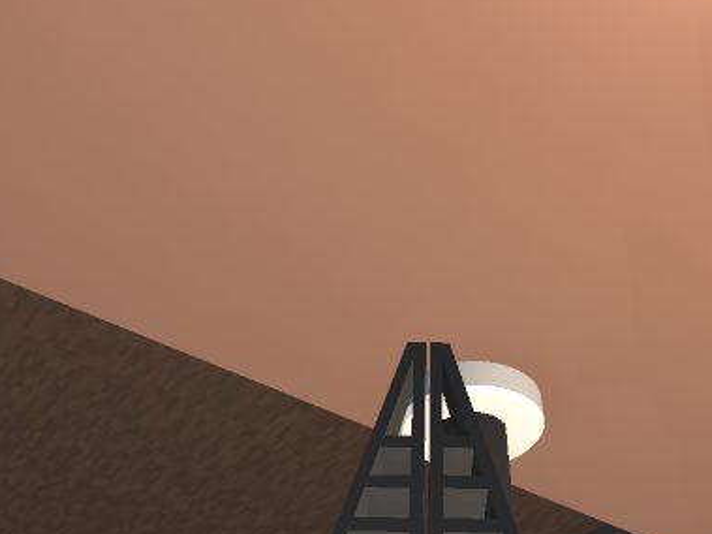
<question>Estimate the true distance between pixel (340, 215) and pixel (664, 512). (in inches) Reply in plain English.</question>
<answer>Straight line: 15 inches.</answer>
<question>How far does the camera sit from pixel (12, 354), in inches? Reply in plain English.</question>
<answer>Its depth is about 82.9 inches.</answer>
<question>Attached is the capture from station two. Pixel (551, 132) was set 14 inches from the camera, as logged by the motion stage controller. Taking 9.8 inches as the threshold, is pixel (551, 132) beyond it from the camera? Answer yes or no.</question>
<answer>yes</answer>
